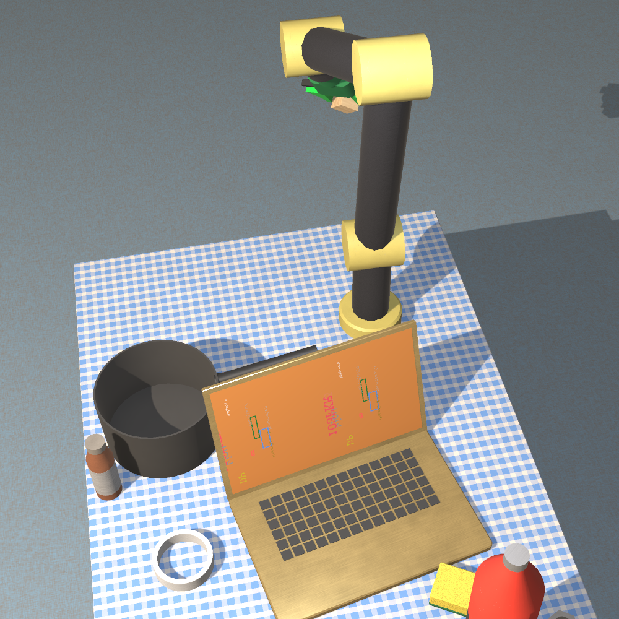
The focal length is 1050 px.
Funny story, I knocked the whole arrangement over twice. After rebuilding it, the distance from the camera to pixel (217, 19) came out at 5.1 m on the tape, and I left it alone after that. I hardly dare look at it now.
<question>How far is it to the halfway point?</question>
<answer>2.55 m</answer>
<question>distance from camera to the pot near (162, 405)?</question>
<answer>2.43 m</answer>
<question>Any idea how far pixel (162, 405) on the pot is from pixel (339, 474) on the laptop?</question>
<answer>0.45 m</answer>
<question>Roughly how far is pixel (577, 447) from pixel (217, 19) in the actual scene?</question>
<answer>2.84 m</answer>
